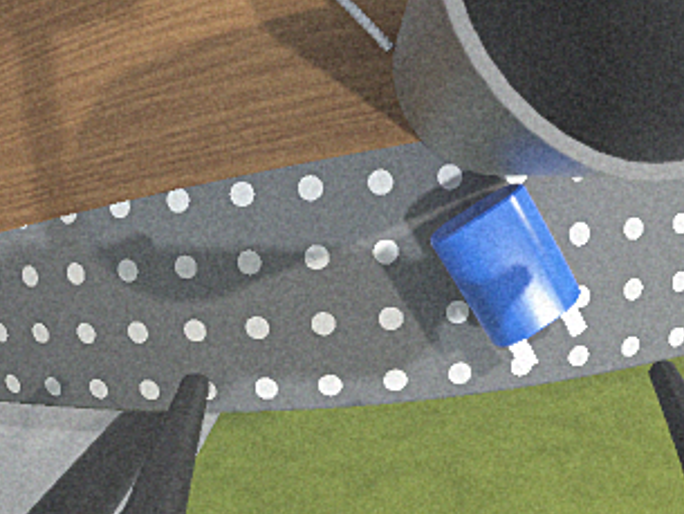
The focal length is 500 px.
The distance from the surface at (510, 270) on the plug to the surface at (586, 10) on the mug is 94 millimetres.
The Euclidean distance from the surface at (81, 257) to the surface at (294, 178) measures 93 millimetres.
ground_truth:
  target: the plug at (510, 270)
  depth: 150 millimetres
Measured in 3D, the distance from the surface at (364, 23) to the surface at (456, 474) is 557 millimetres.
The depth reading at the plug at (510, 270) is 150 millimetres.
